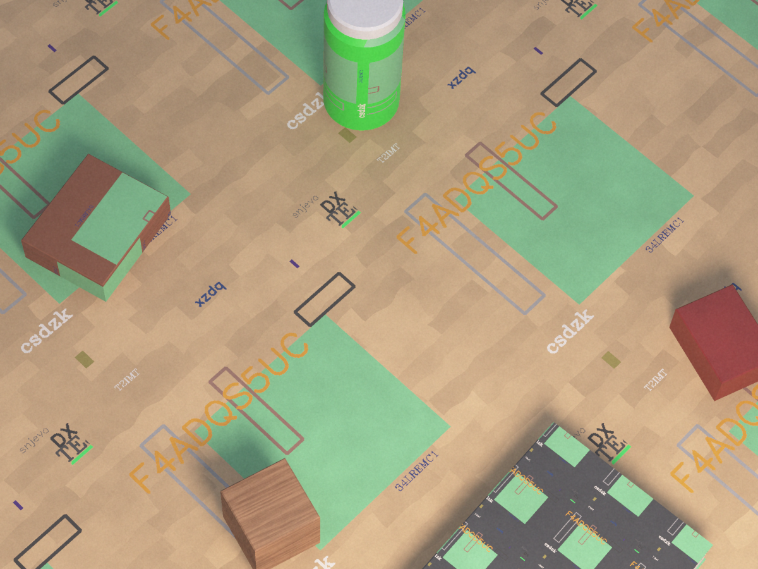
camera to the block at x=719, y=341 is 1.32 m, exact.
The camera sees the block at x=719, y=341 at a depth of 1.32 m.
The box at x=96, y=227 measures 0.07 m across.
